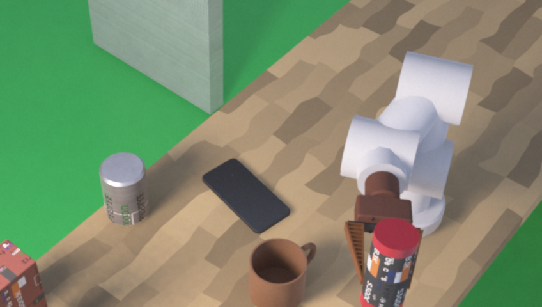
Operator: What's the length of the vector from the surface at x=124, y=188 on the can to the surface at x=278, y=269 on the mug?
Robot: approx. 0.28 metres
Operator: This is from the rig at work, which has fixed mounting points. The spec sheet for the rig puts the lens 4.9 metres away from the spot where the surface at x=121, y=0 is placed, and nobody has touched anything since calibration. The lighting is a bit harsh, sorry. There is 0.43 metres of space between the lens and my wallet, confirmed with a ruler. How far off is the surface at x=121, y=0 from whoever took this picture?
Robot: 4.9 metres
